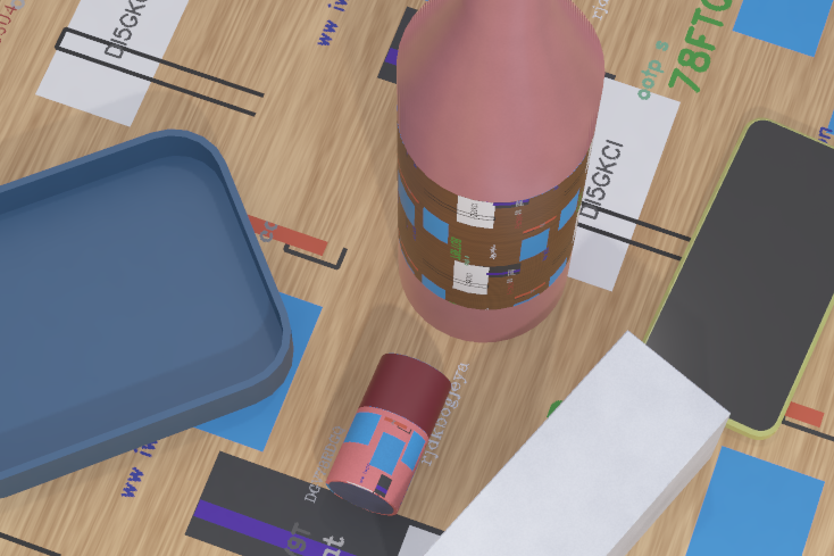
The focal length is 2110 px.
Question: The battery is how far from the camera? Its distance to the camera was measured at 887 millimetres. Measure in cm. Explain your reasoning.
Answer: Depth = 88.7 cm (from the question)
There's nothing to calculate: the depth is 88.7 cm.
